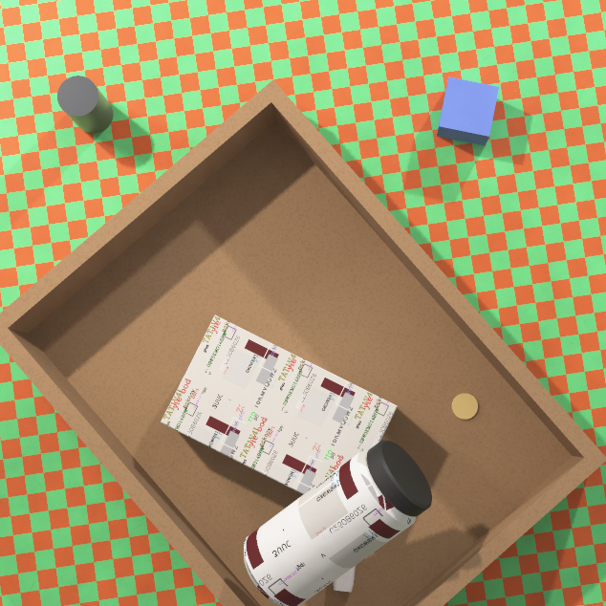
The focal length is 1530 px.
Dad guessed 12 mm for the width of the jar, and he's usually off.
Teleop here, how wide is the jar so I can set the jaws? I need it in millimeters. Probably around 65 mm.
